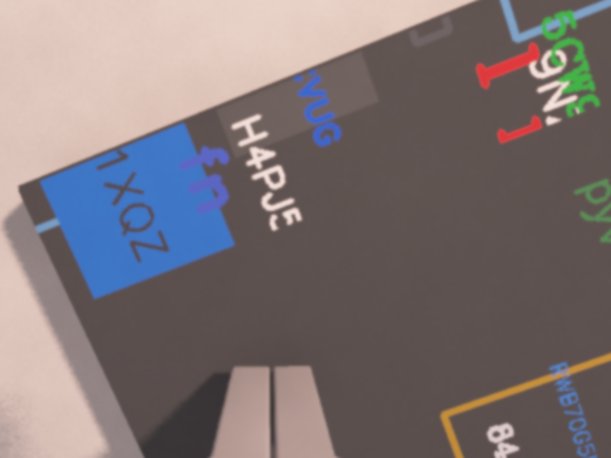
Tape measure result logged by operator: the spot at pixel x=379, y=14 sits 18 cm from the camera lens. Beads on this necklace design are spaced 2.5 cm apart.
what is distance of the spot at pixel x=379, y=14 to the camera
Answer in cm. 18 cm
